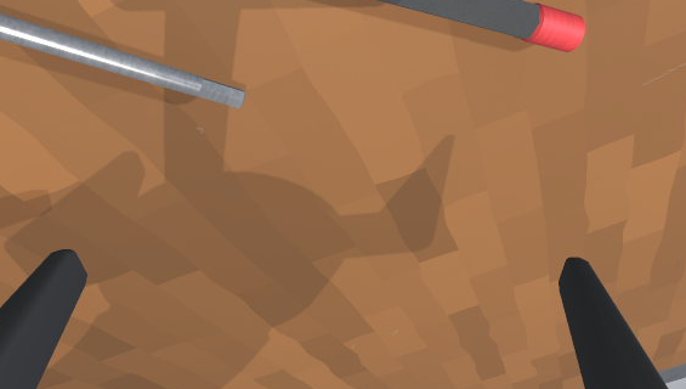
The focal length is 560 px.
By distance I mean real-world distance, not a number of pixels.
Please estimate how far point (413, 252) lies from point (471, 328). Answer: The straight-line distance between point (413, 252) and point (471, 328) is 9.3 centimetres.
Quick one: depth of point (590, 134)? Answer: Point (590, 134) has a depth from the camera of 17.6 centimetres.
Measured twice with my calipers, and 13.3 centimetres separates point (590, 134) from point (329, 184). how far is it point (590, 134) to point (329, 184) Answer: Between point (590, 134) and point (329, 184), the distance is 13.3 centimetres.
